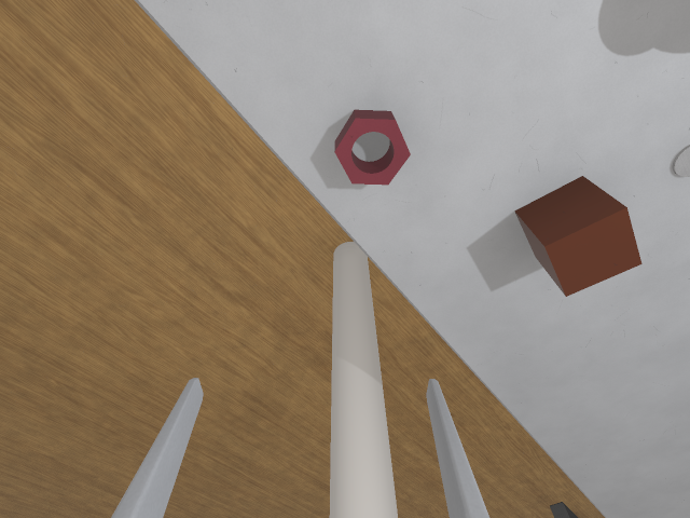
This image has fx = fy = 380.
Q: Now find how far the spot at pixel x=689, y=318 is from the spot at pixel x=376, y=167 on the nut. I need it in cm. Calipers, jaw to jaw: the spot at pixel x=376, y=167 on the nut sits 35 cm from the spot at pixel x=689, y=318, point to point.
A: From what you told me, 35 cm.
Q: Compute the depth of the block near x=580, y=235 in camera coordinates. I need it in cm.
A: 25.2 cm.
